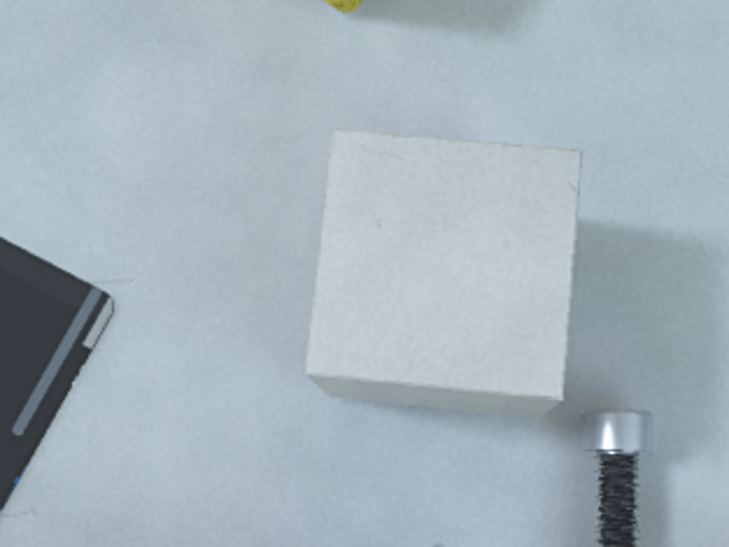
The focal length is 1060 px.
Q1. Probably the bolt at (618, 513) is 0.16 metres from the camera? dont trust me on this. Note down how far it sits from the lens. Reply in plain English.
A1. The camera is 0.176 metres from the bolt at (618, 513).

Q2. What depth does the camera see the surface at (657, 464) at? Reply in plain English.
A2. Maybe 0.185 metres.

